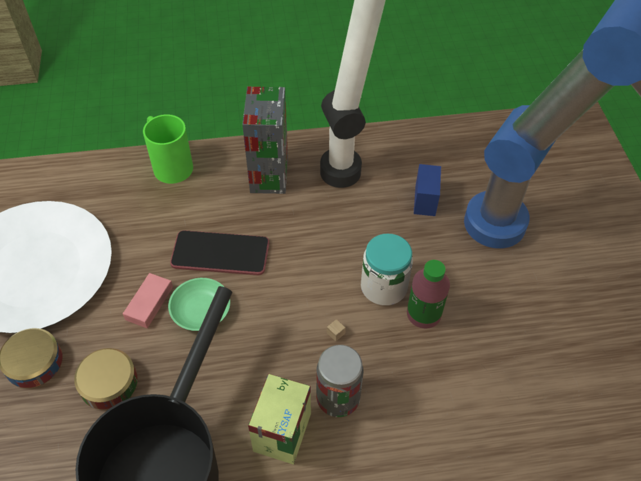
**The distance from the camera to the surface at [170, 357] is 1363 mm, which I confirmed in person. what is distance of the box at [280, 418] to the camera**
That's 1166 mm.

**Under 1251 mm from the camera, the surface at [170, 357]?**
Nope.

